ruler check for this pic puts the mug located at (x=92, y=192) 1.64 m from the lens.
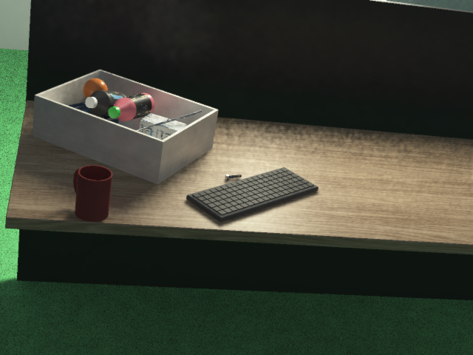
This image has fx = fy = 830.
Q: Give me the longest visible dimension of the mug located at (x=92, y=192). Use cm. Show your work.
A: Distance = 164.0 cm (given)
Endpoints: (92, 165), (92, 221)
Size in the image = 221 - 165 = 56 px
True size = distance × size in the image / focal length = 164.0 × 56 / 830 = 11.1 cm
